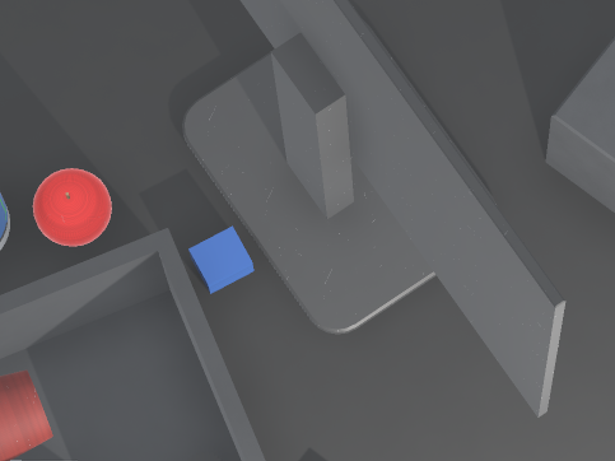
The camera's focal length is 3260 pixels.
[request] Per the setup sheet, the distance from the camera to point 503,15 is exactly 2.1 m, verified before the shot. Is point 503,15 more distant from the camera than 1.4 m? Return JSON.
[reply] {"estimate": true}
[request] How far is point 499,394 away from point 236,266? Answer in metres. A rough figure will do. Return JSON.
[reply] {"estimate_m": 0.2}
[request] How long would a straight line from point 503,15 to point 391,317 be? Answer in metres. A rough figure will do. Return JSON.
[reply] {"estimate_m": 0.2}
